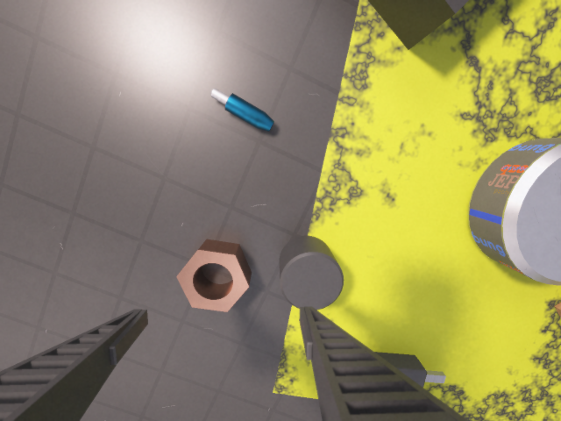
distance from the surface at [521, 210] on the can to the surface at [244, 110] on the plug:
160 millimeters
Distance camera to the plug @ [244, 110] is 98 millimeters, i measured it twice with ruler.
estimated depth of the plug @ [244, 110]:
98 millimeters
